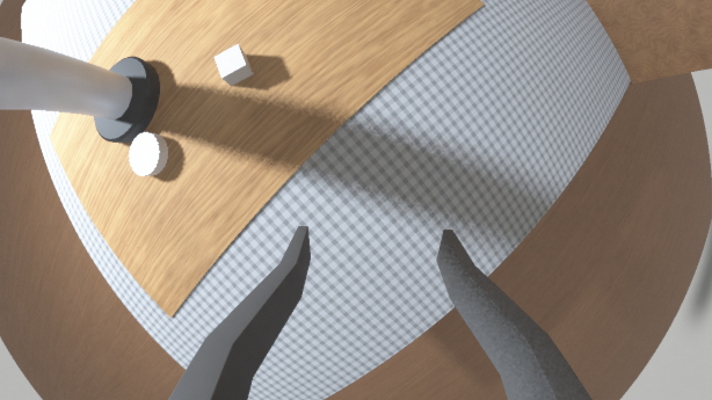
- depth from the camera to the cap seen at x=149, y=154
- about 191 millimetres
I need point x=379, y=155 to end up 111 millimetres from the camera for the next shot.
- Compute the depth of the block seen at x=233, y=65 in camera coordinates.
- about 184 millimetres
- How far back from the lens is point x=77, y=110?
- about 121 millimetres
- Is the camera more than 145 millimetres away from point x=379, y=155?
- yes
